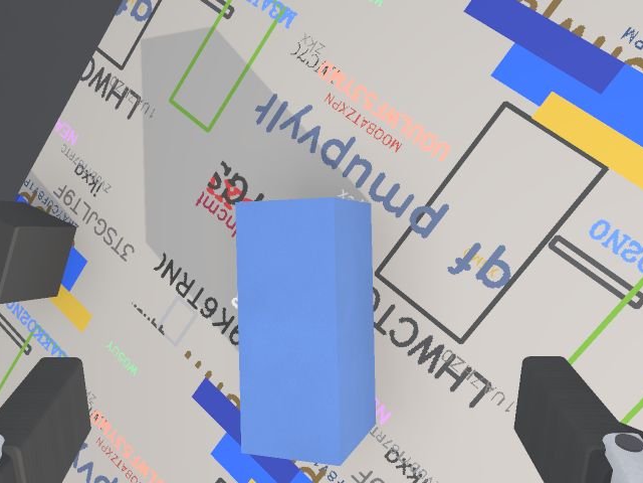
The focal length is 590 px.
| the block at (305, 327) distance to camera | 0.22m |
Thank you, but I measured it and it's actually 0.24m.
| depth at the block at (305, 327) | 0.24m |
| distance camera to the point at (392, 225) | 0.28m |
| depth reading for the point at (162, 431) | 0.33m |
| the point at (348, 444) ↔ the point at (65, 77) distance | 1.57m |
